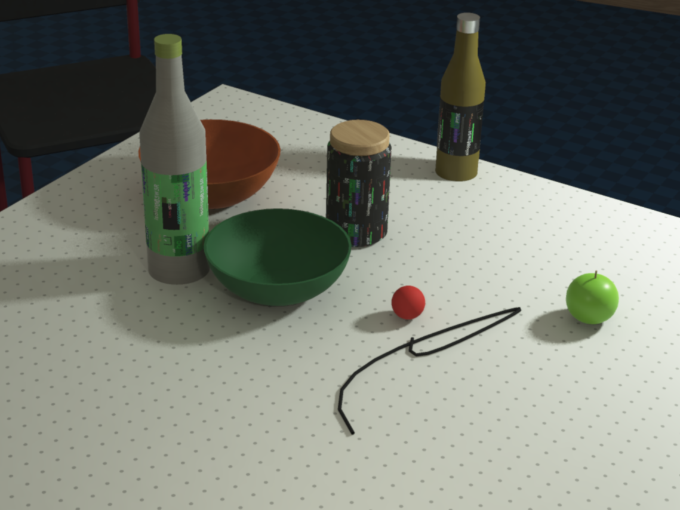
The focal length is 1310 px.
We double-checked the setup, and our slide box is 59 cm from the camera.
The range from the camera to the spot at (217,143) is 182 cm.
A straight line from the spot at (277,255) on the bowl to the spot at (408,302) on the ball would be 20 cm long.
